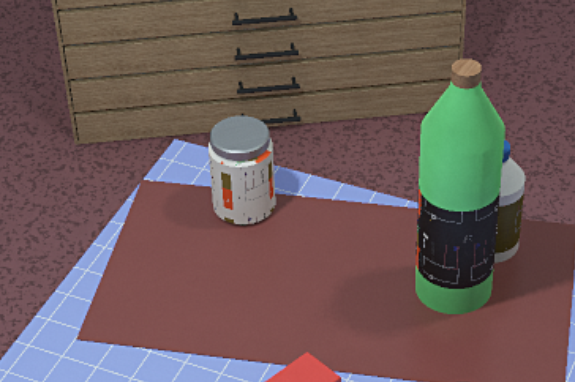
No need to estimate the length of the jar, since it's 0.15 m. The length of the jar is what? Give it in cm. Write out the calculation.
True span: about 15.0 cm (your figure)
So the length is 15.0 cm.
